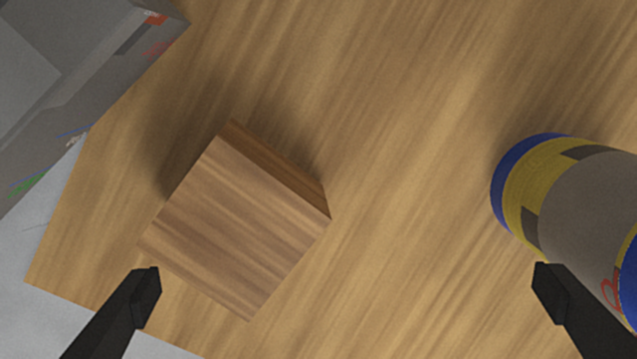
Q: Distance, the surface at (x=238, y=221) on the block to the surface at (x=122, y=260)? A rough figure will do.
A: 4 inches
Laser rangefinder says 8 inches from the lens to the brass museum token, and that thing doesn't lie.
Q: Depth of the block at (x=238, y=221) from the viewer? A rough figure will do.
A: 7 inches
